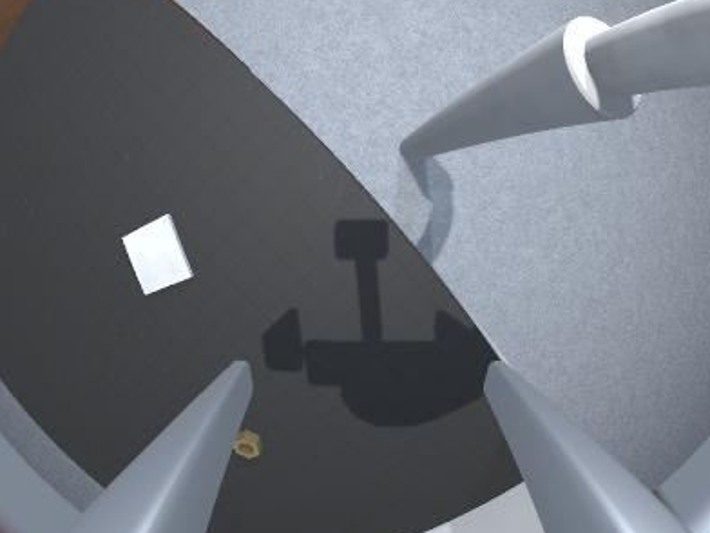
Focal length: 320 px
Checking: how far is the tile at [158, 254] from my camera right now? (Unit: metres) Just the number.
0.224

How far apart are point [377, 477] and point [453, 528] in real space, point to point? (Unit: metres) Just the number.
0.201

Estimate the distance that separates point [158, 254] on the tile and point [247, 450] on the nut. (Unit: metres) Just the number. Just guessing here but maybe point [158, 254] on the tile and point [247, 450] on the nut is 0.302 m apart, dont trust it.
0.208

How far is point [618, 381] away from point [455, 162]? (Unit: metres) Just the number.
1.602

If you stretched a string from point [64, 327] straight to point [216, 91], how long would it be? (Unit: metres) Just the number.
0.297

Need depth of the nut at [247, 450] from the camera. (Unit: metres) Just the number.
0.274

